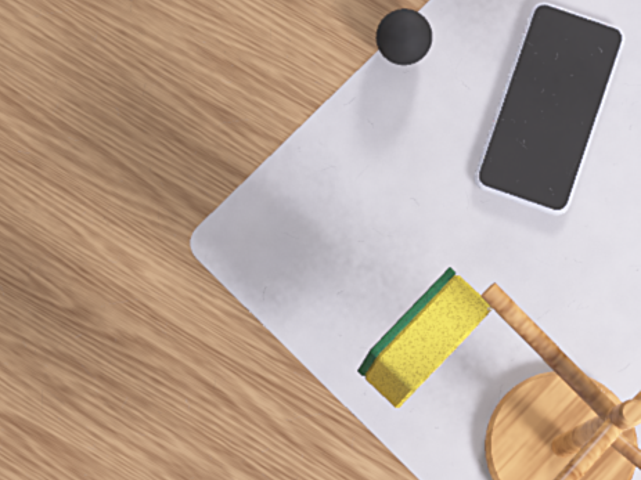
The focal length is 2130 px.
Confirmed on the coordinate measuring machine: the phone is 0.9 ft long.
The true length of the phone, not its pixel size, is 0.9 ft.
